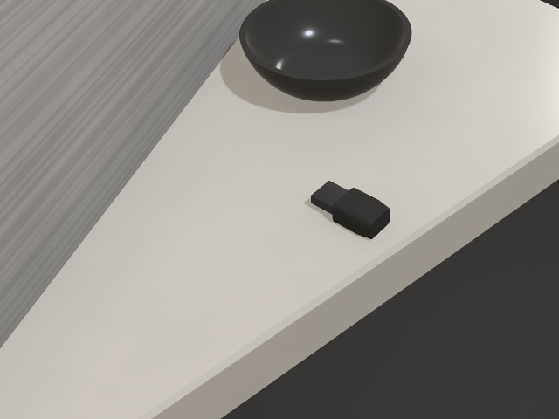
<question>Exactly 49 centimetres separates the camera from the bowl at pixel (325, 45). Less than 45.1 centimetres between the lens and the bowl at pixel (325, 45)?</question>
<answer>No.</answer>
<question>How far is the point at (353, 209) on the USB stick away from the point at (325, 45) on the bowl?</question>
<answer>14.2 centimetres.</answer>
